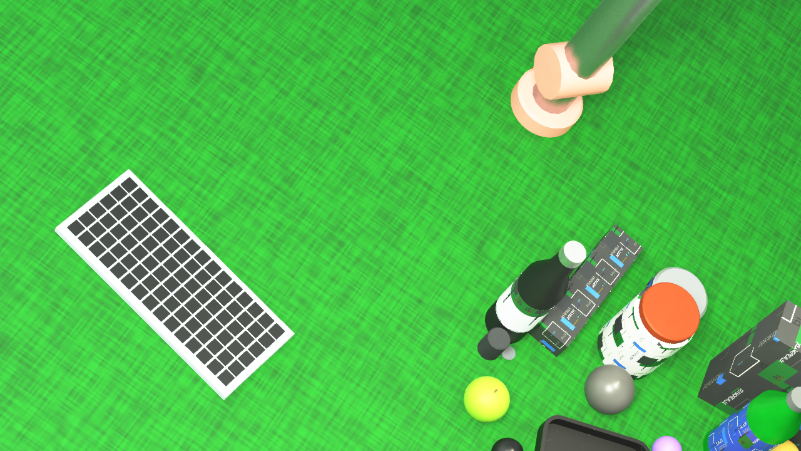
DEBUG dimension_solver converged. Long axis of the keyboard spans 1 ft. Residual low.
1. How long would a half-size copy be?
0.5 ft
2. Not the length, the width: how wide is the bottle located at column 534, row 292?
0.2 ft
